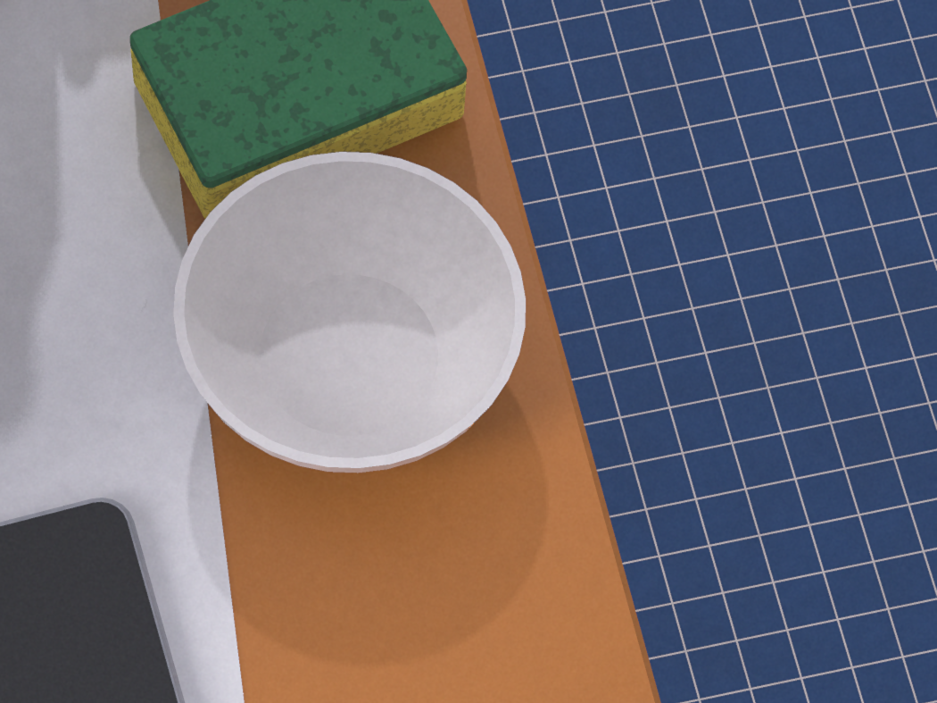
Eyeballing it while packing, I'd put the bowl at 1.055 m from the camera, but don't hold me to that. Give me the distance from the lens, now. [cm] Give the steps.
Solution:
True size ≈ 9.9 cm
Edges: (231, 192), (468, 429)
Size in the image = √((468 − 231)² + (429 − 192)²) = 335 px
Focal length ≈ 3680 px
Depth = focal length × true size / size in the image = 3680 × 9.9 / 335 = 108.8 cm
